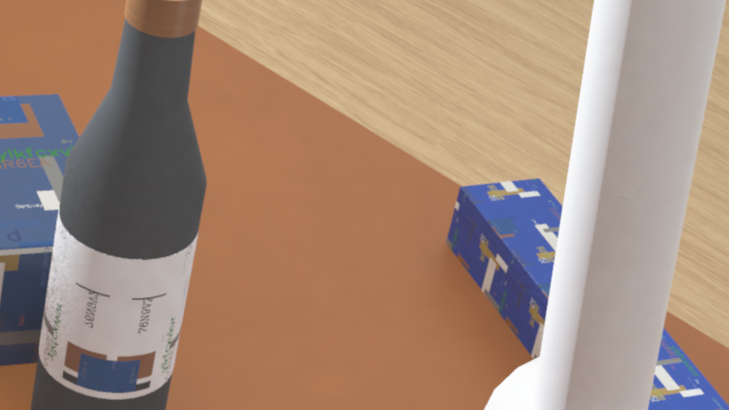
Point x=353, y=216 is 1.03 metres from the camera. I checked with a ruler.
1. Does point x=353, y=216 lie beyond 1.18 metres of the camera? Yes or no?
No.
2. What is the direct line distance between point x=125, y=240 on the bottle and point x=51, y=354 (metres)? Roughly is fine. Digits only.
0.06
